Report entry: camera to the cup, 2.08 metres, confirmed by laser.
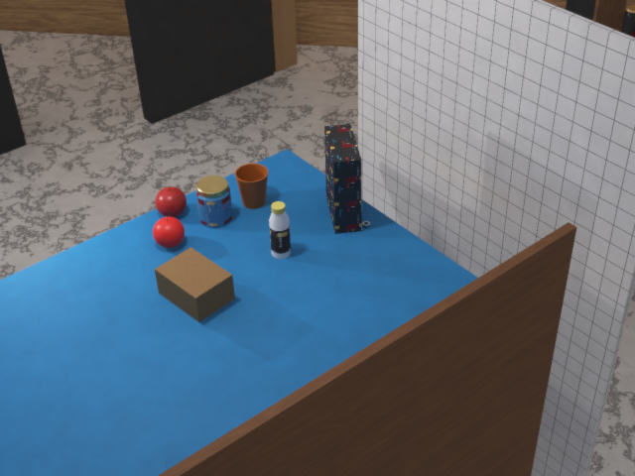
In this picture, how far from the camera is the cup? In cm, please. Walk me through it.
Depth ≈ 208.0 cm (from the question)
So the depth is 208.0 cm.
